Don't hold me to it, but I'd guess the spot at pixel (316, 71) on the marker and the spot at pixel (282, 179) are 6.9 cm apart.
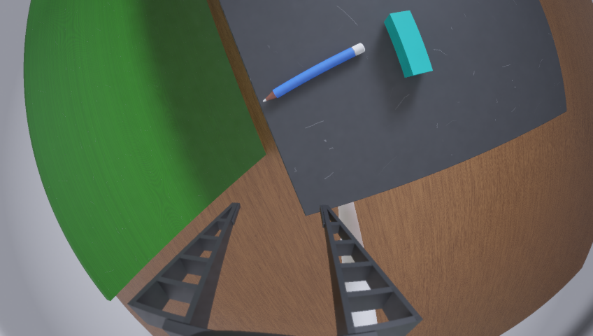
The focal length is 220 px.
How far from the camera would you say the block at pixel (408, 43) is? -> It's roughly 19.4 cm from the lens.
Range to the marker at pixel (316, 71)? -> I'd estimate 23.6 cm.
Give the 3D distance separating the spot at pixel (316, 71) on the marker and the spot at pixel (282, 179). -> It comes to 110.6 cm.
